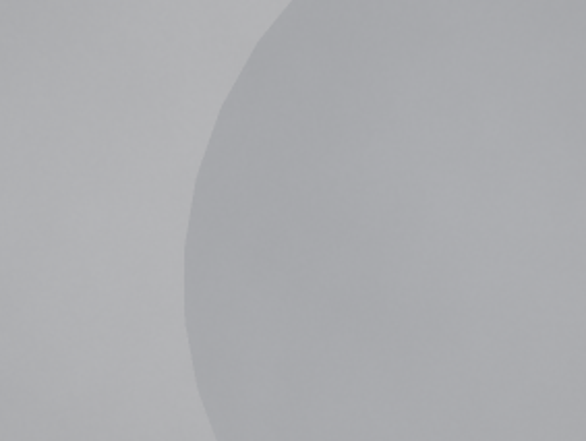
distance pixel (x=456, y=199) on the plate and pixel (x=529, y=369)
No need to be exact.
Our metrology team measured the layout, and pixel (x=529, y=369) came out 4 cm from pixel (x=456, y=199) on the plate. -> 4 cm
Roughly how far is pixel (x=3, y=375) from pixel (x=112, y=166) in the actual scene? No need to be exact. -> about 5 cm
